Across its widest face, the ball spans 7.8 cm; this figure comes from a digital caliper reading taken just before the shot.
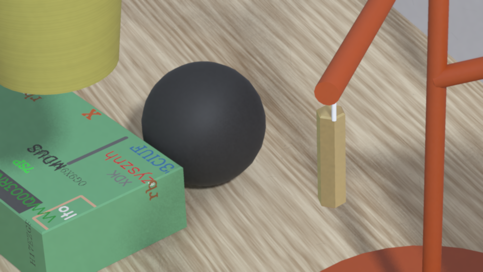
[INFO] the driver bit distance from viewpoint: 69.5 cm
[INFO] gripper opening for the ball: 7.8 cm
